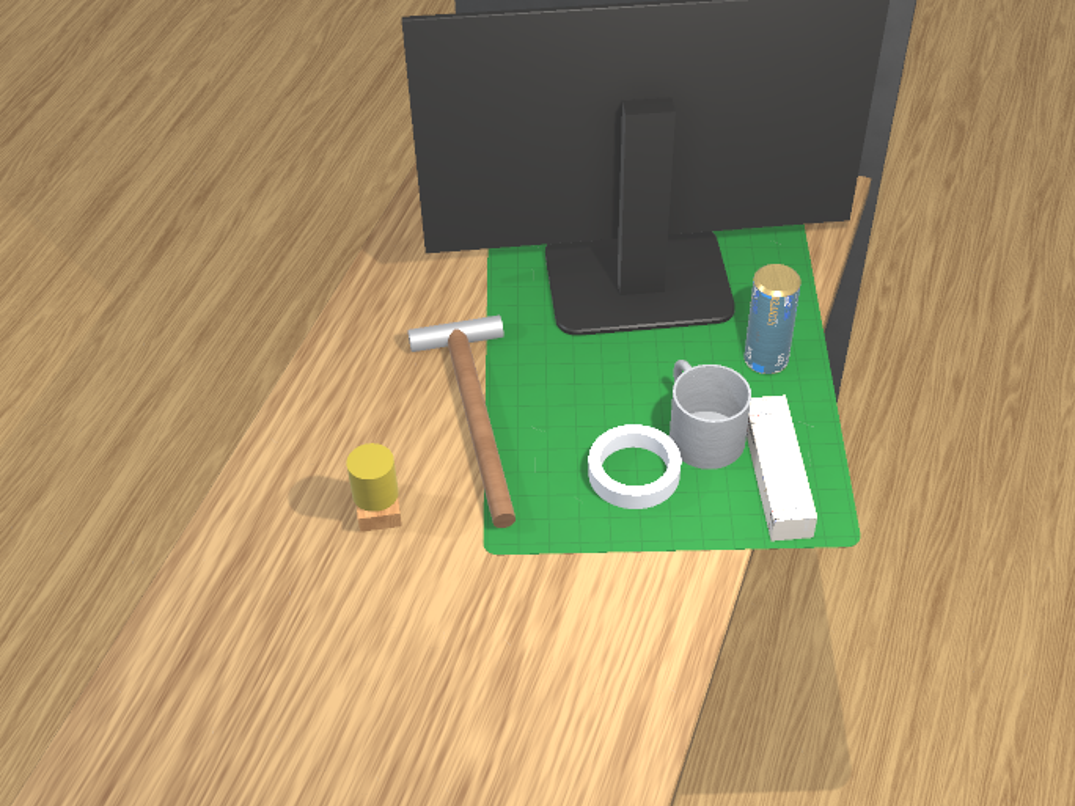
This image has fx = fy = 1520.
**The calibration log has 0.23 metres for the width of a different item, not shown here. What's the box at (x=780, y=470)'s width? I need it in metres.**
0.05 metres

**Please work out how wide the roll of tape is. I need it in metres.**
0.1 metres

